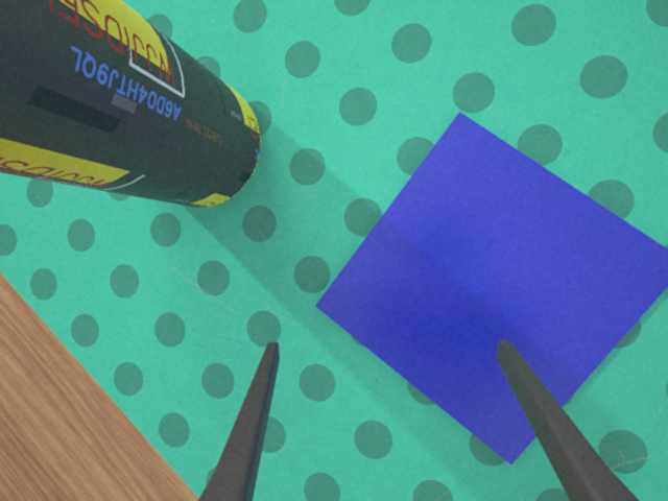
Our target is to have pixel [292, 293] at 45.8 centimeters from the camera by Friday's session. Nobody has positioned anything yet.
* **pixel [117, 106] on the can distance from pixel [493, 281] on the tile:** 13.3 centimeters.
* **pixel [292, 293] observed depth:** 18.4 centimeters.
